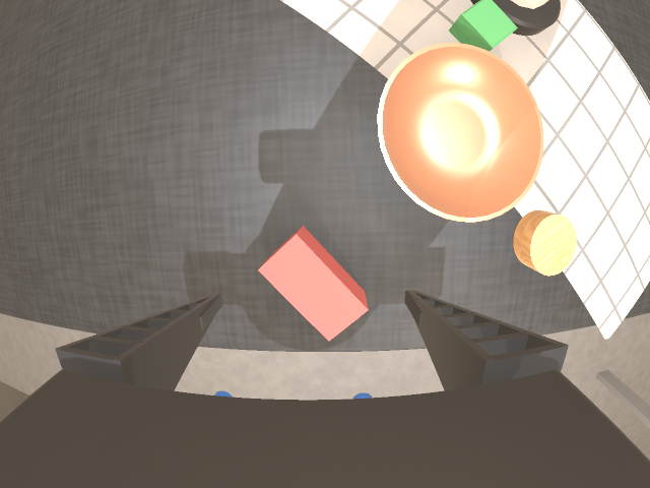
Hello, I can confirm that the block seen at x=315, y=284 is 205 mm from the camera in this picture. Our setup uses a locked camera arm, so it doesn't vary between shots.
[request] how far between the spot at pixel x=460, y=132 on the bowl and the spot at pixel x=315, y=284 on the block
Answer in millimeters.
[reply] 150 millimetres
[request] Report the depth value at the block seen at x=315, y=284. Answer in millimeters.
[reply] 205 millimetres
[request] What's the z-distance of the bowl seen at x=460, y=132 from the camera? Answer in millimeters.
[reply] 210 millimetres
